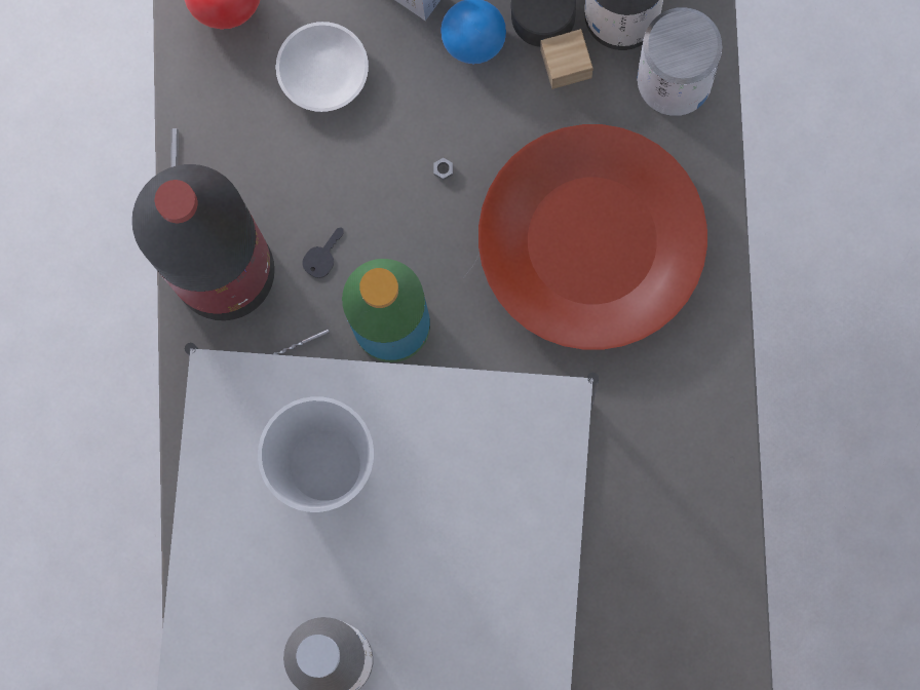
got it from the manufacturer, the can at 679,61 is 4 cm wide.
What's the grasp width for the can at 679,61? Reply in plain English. 4 cm
